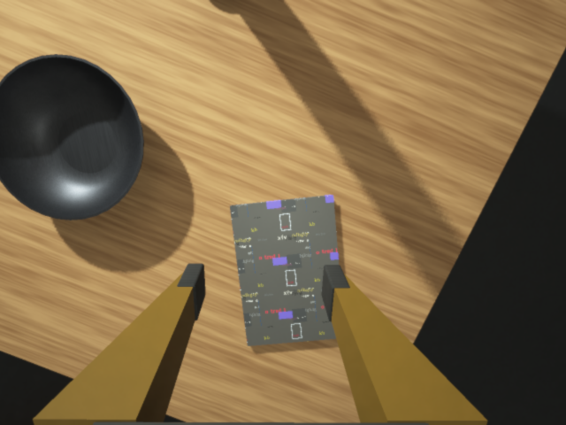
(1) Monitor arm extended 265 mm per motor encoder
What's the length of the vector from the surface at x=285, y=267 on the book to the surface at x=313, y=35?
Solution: 304 mm
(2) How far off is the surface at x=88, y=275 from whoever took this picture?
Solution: 441 mm
